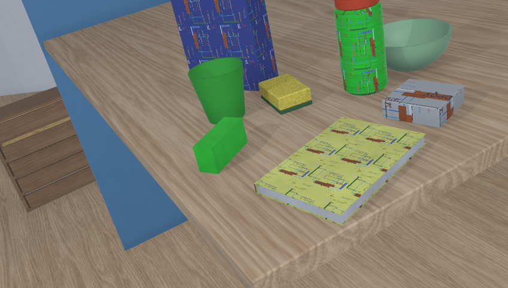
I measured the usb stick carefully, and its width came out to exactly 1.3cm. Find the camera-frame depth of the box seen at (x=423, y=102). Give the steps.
Real size ~ 9.7 cm
Edges: (385, 98), (458, 107)
Size in the image = sqrt((458 - 385)**2 + (107 - 98)**2) = 74 px
Focal length ~ 500 px
Distance from the camera = focal length * real size / size in the image = 500 * 9.7 / 74 = 65.5 cm
